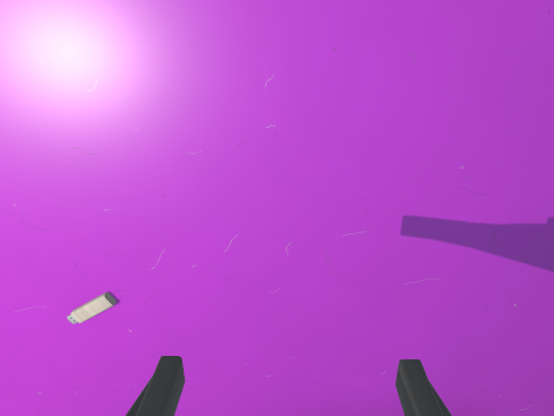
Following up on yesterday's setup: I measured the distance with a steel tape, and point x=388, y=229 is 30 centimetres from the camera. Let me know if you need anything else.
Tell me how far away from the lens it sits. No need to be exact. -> 30 centimetres
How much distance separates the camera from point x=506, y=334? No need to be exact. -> 34 centimetres
